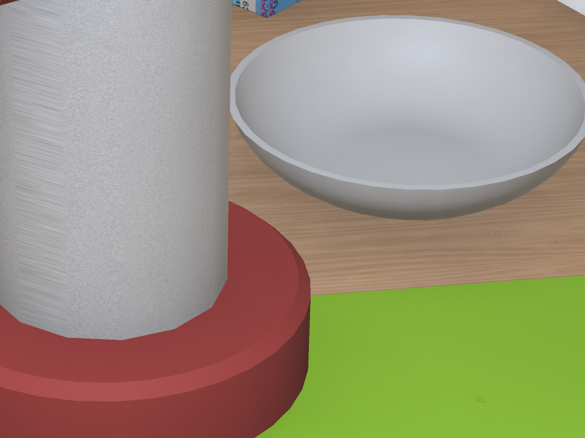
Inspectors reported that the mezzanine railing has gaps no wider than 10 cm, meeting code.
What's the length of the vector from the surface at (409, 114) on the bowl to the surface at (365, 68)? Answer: 2.5 cm
